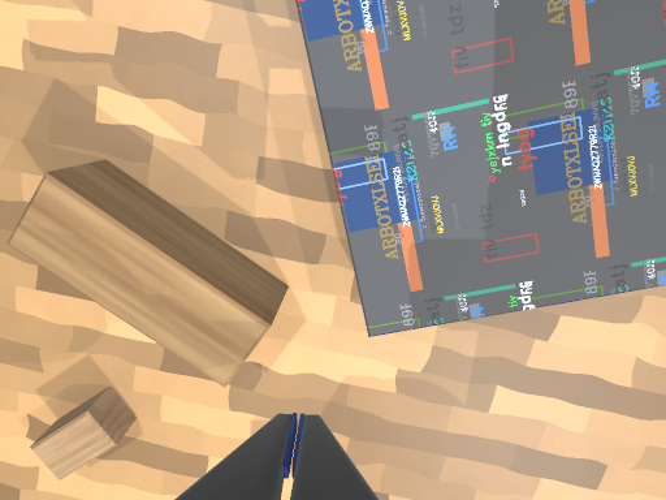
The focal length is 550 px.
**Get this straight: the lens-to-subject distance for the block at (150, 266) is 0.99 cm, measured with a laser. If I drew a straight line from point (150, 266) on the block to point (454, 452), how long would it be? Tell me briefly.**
Roughly 16.1 cm in a straight line.

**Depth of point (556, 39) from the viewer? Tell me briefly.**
Maybe 16.9 cm.

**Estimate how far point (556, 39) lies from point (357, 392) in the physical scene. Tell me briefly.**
Just about 16.3 cm.

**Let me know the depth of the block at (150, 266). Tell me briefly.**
That 0.99 cm doesn't fit this picture. I'd estimate 19.1 cm.

